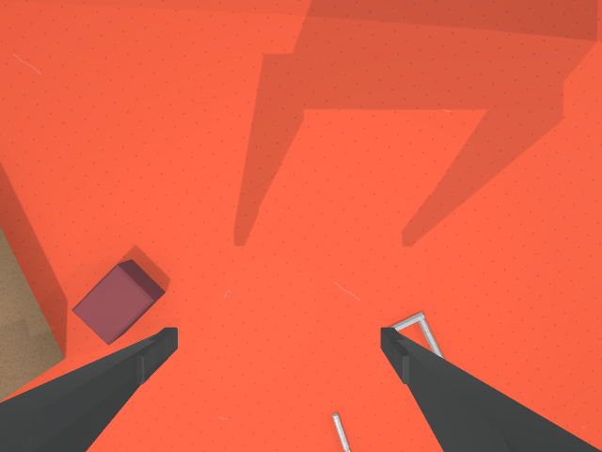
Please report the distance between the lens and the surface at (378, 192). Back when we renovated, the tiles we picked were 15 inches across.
9.1 inches
